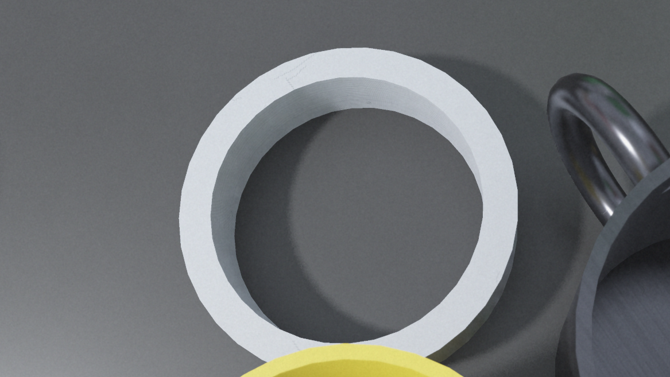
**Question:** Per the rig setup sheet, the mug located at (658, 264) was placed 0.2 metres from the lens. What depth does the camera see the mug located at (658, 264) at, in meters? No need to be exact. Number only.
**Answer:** 0.2

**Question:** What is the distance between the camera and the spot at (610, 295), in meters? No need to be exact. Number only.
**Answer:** 0.2

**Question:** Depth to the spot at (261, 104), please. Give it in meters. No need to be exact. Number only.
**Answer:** 0.21

